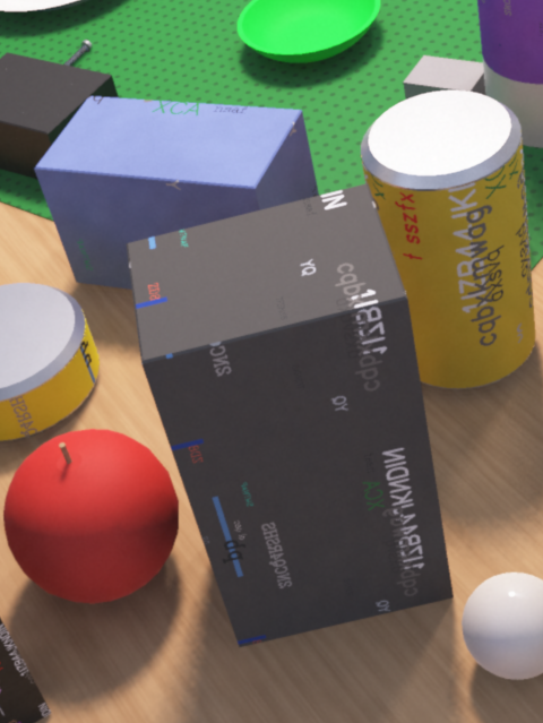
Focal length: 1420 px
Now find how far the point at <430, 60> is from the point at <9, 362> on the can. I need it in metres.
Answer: 0.312 m
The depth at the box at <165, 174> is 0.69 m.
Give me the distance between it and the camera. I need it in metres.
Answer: 0.69 m
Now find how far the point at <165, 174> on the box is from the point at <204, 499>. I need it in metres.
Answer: 0.226 m
